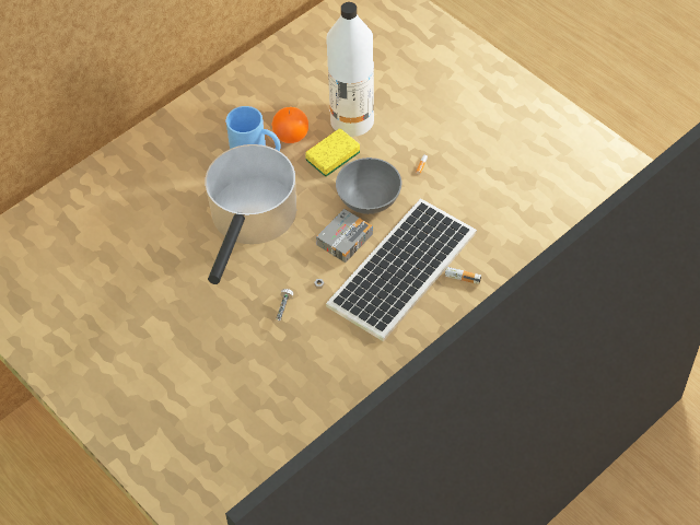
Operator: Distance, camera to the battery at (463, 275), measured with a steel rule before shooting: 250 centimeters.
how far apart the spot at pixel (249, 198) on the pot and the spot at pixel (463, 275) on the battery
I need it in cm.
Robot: 44
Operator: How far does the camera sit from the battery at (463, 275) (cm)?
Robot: 250
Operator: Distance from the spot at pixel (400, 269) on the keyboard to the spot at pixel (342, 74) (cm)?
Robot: 38
